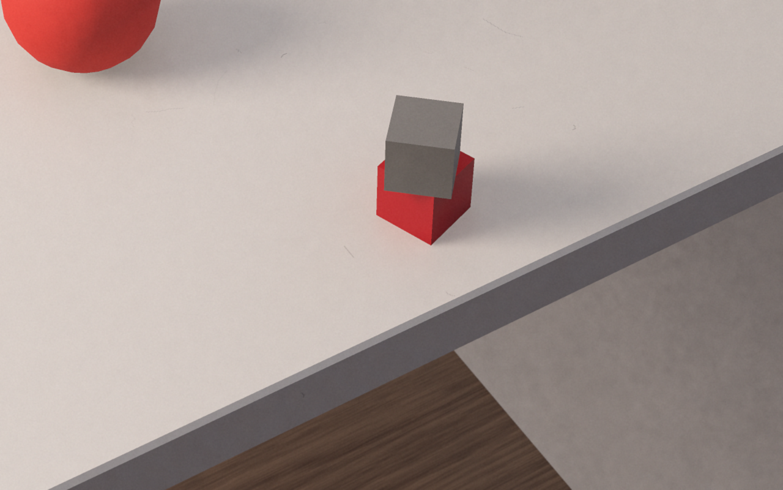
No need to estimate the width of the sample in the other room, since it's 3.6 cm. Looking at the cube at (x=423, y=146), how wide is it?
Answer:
3 cm
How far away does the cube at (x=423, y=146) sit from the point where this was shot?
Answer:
61 cm
